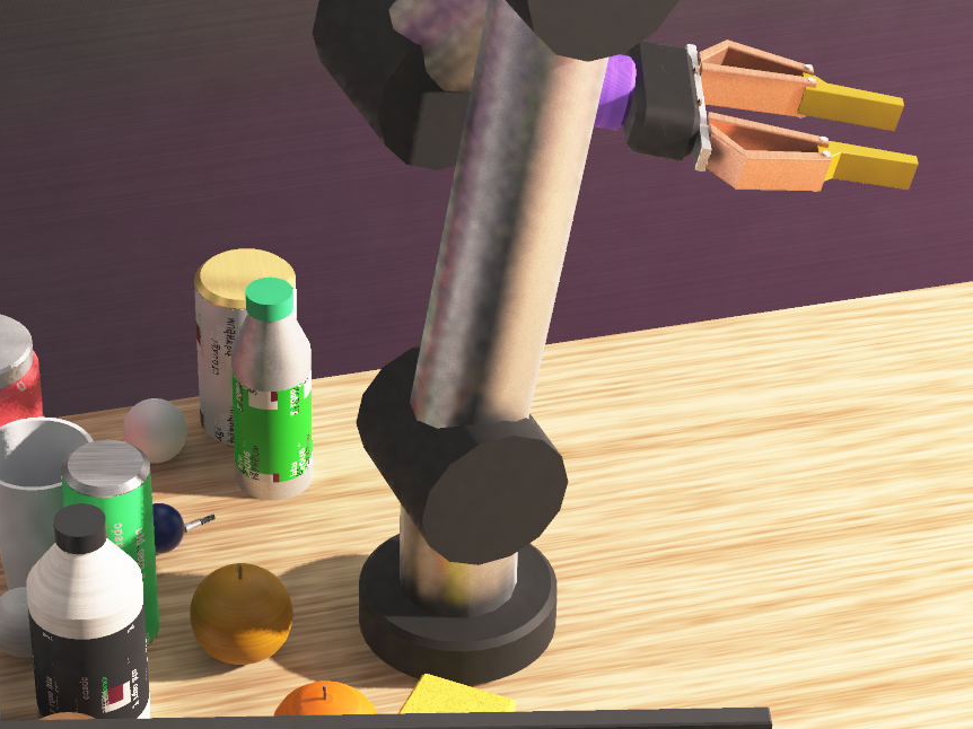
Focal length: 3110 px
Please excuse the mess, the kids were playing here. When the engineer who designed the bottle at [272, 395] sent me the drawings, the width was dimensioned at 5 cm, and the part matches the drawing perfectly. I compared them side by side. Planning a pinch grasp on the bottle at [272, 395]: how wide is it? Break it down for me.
Physical span: about 5.0 cm (from the question)
So the width is 5.0 cm.
